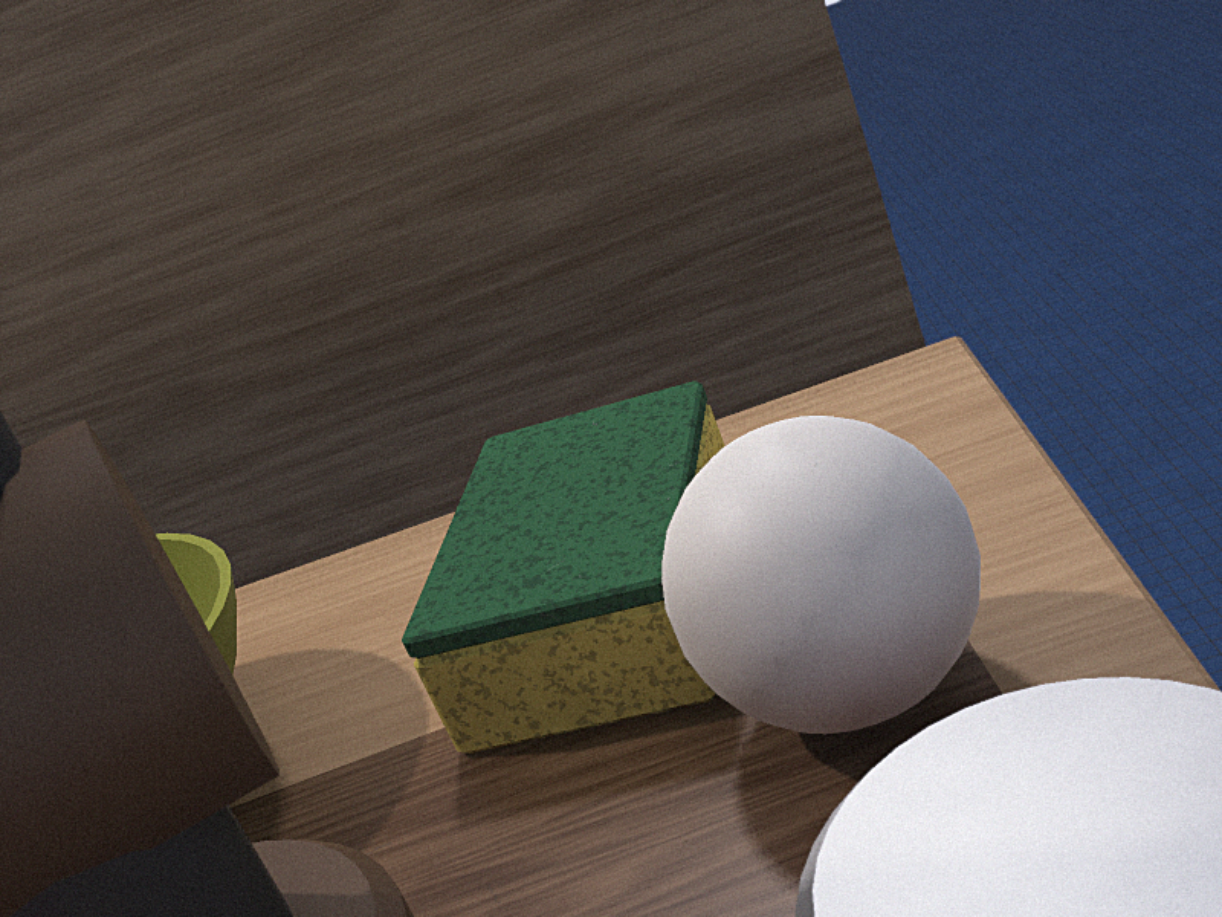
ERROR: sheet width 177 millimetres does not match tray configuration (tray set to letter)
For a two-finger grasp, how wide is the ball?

62 millimetres

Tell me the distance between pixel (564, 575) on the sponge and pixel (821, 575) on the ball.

80 millimetres

